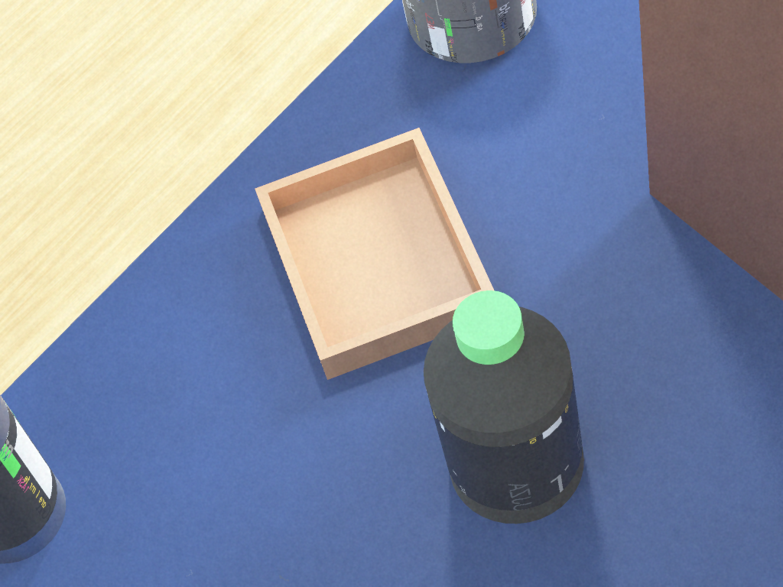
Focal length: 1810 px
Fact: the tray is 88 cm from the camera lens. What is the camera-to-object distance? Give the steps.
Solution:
Distance from the camera = 88.0 cm (from the question)
No estimate is needed, so the answer is 88.0 cm.
